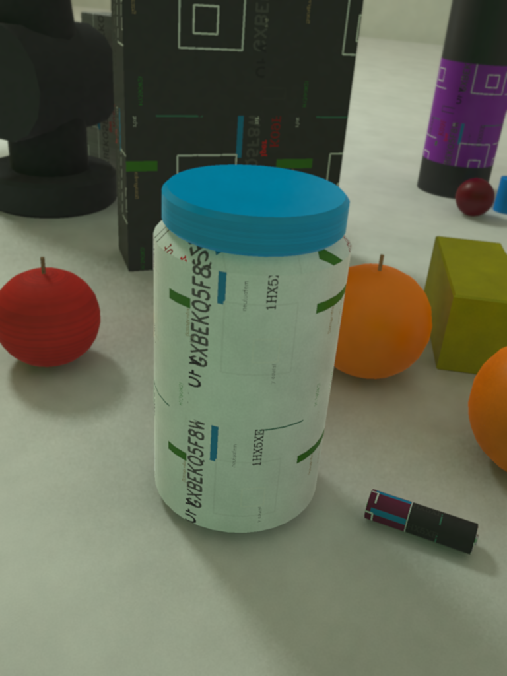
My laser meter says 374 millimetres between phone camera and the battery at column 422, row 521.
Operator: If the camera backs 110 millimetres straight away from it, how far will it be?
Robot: 484 millimetres
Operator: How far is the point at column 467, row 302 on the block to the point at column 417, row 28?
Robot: 3937 millimetres
